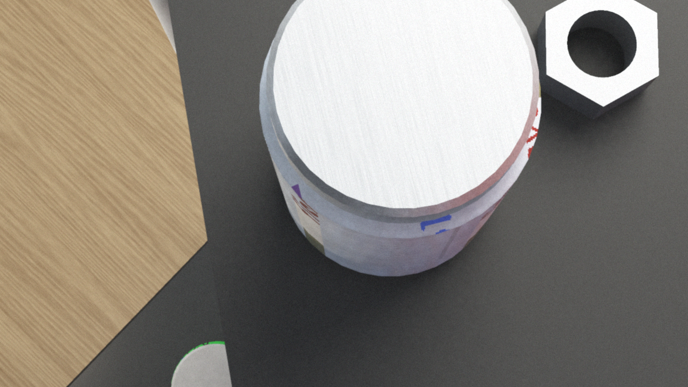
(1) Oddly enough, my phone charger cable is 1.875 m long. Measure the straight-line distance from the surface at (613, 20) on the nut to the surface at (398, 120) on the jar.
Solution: 0.152 m
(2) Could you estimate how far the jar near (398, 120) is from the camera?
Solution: 0.326 m
